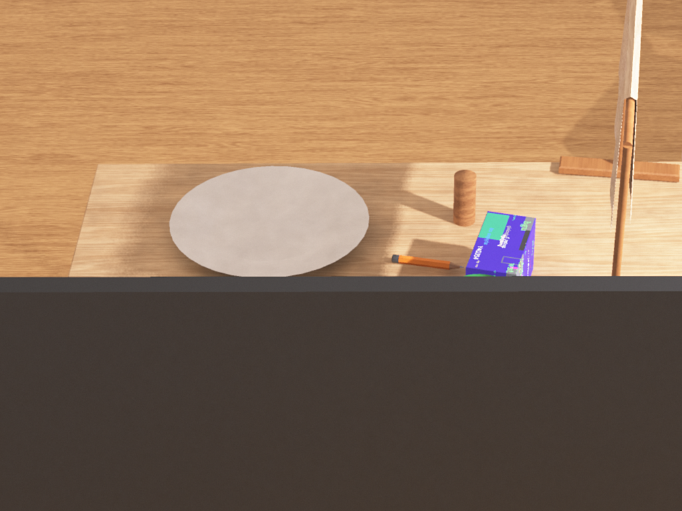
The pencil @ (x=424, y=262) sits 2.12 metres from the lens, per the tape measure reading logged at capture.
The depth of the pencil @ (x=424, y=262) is 2.12 metres.
